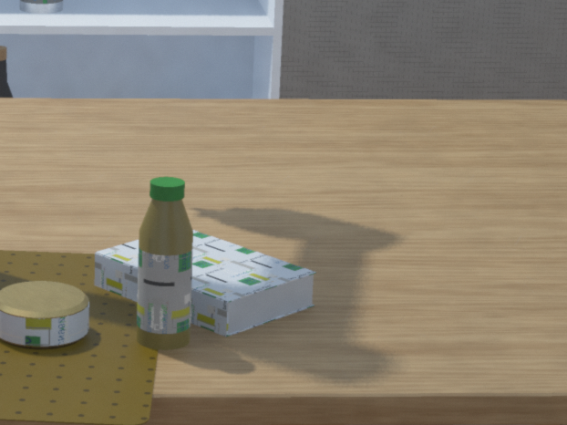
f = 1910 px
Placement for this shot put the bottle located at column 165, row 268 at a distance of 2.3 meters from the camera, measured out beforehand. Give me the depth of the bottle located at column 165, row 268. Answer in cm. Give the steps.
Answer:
Depth ≈ 230.0 cm (as stated)
Answer: 230.0 cm
